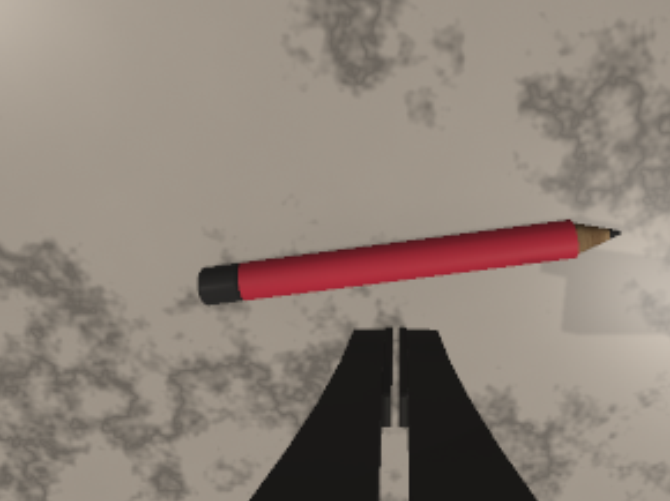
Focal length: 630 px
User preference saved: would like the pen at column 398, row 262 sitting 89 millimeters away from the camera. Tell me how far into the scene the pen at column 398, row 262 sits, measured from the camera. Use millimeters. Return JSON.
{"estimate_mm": 171}

